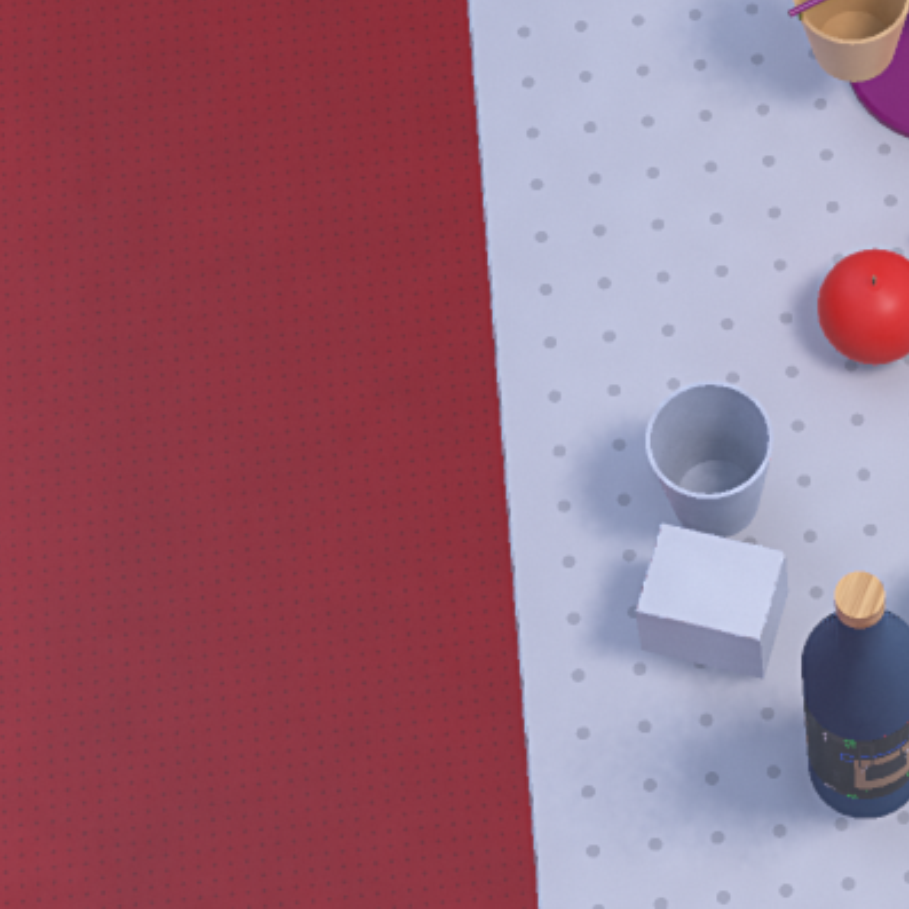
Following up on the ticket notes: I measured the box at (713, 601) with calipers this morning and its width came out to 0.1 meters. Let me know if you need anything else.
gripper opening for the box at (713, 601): 0.1 meters.
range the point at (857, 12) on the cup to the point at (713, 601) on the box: 0.48 meters.
